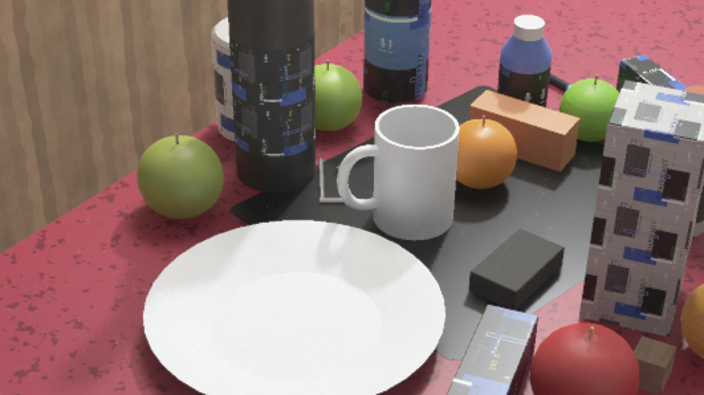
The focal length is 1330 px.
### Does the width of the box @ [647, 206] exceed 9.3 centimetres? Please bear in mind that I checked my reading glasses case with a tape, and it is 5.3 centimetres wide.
no

